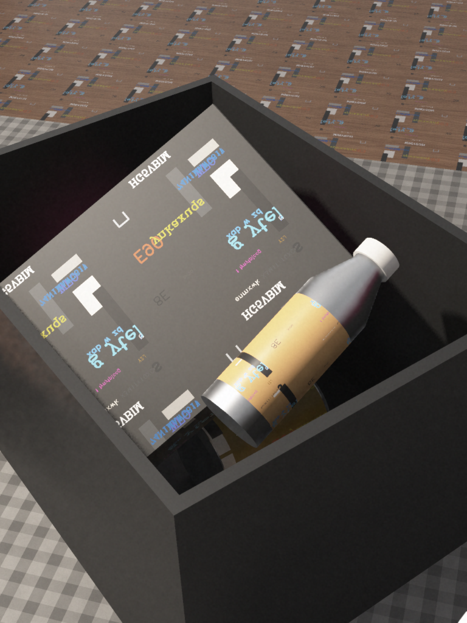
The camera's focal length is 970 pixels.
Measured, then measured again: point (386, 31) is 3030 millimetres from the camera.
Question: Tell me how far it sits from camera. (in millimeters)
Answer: 3030

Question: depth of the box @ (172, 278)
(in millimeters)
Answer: 706

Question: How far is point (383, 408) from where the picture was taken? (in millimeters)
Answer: 571

